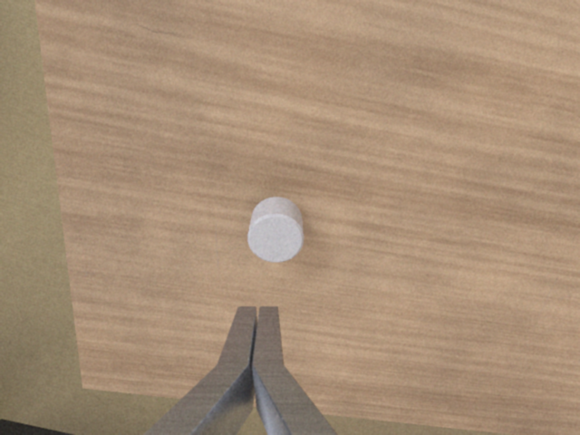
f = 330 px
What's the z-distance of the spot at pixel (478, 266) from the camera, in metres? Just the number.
0.202
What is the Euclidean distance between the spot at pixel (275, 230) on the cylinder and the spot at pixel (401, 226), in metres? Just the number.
0.075
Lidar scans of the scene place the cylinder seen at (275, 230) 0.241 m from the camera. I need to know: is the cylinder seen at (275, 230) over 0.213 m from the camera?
Yes
